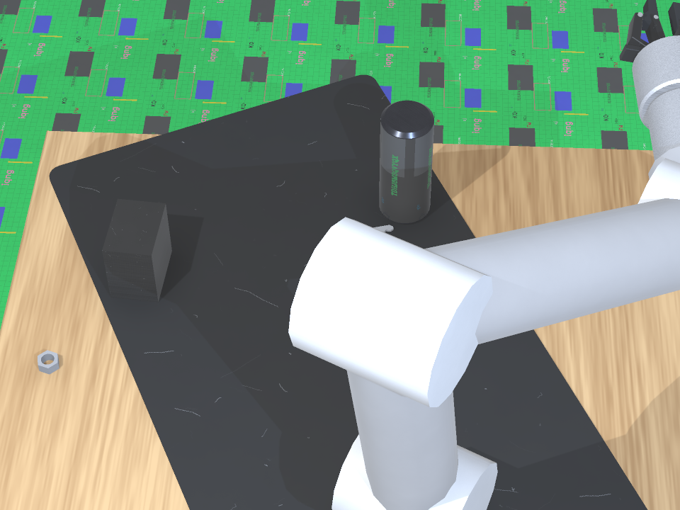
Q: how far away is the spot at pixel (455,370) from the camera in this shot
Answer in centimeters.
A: 111.9cm.
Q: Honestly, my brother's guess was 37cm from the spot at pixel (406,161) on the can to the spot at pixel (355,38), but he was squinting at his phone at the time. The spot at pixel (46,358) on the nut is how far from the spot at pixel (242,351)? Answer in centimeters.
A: 19cm.
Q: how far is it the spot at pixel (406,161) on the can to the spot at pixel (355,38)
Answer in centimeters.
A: 156.5cm.
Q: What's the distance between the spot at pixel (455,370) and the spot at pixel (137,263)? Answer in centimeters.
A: 56.1cm.
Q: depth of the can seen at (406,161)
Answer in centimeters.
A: 163.3cm.
